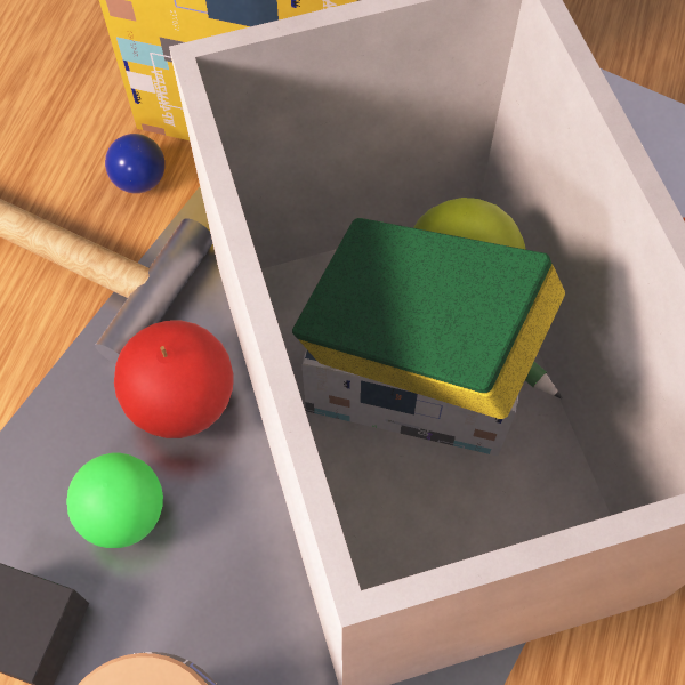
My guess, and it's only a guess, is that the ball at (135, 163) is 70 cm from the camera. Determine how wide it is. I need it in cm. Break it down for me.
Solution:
Depth ≈ 70.2 cm
Opposite edges: (113, 142), (156, 184)
Apparent size = sqrt((156 - 113)^2 + (184 - 142)^2) = 60 px
Focal length ≈ 990 px
Physical size = depth * apparent size / focal length = 70.2 * 60 / 990 = 4.3 cm
